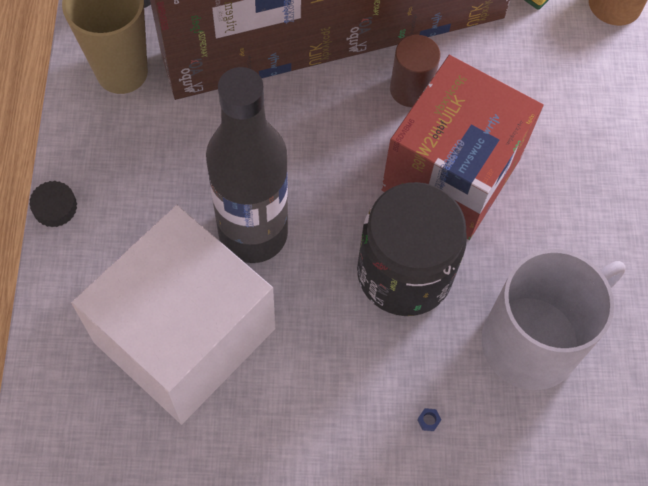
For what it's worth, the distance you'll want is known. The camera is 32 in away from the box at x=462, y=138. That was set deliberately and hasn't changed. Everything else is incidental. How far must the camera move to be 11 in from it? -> 21 in
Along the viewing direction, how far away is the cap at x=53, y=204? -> 34.1 in
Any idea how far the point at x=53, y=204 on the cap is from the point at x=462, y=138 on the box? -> 13.6 in
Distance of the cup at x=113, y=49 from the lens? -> 33.5 in
